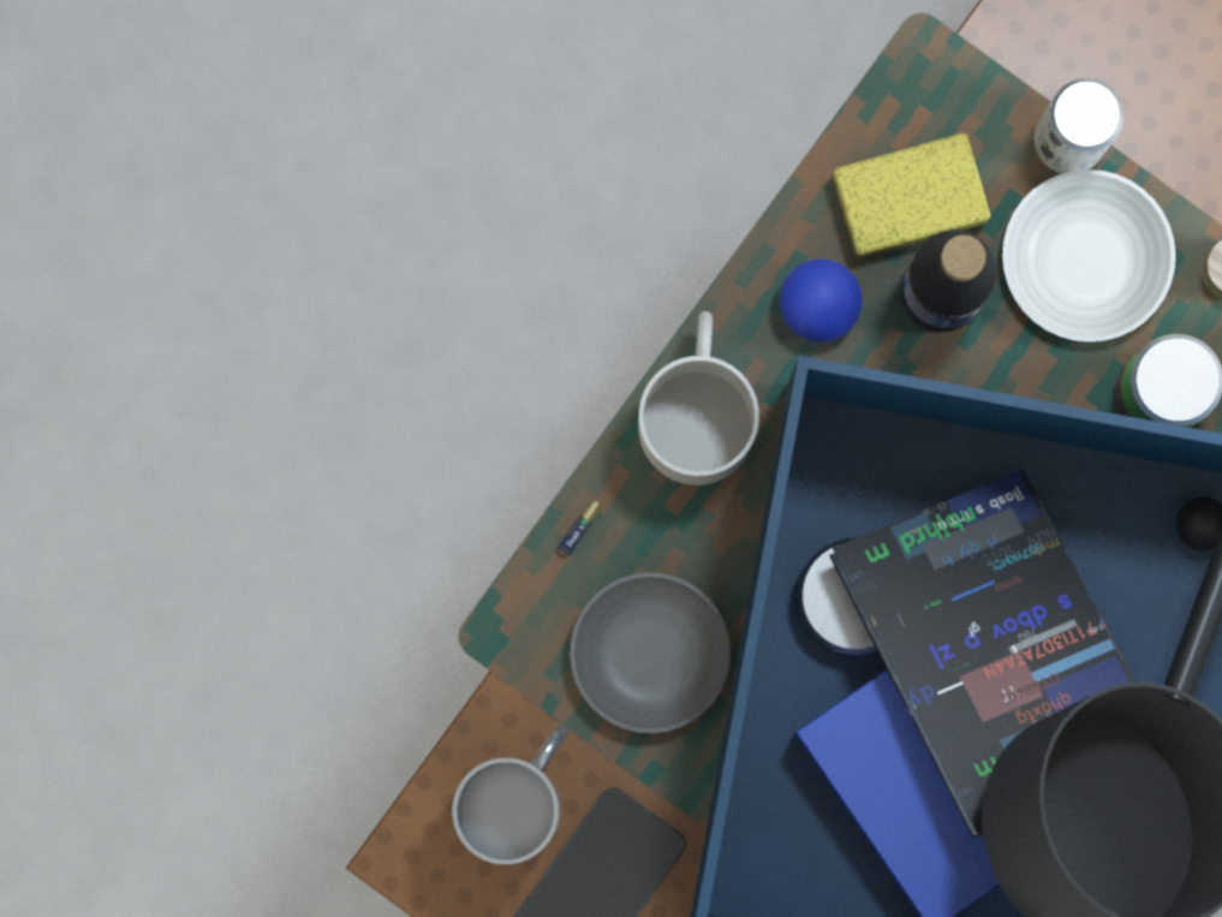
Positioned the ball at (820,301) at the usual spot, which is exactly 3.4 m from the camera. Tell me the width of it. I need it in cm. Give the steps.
Distance from the camera = 340.0 cm (your figure)
Opposite edges: (791, 330), (849, 272)
Apparent span = sqrt((849 - 791)**2 + (330 - 272)**2) = 82 px
Focal length ~ 4690 px
Physical span = distance from the camera * apparent span / focal length = 340.0 * 82 / 4690 = 5.9 cm
